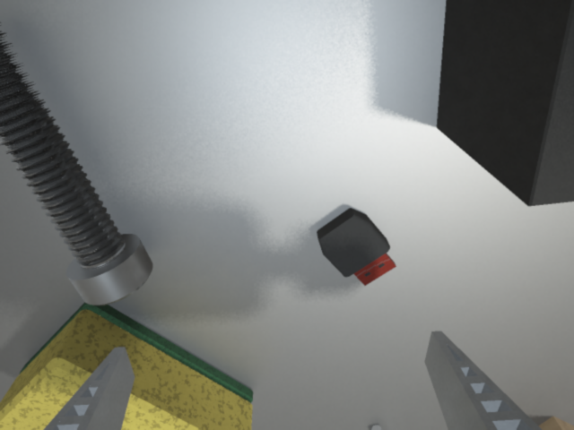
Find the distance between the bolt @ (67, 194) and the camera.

118 mm

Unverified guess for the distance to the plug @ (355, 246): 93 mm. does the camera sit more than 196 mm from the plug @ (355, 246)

no

